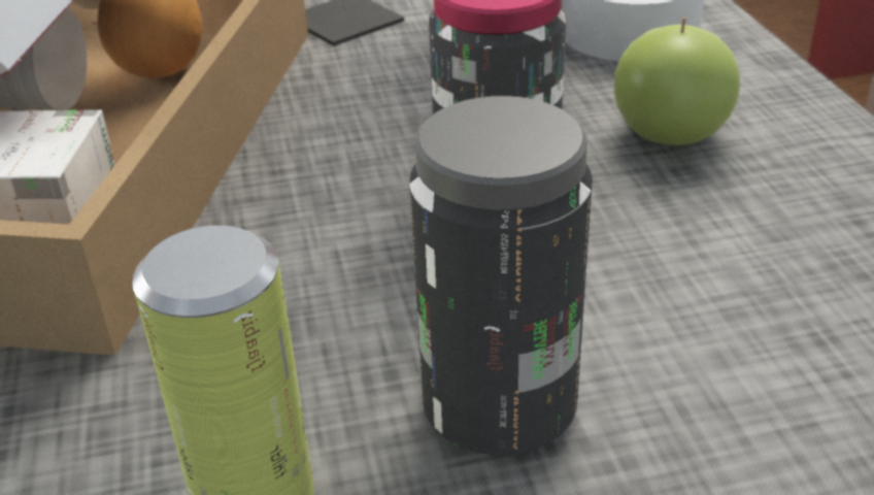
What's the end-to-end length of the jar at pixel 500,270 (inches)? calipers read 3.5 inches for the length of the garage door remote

about 6 inches

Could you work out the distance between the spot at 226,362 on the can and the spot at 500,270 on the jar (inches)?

about 4 inches

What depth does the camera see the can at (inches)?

about 14 inches

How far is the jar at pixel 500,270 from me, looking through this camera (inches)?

about 16 inches

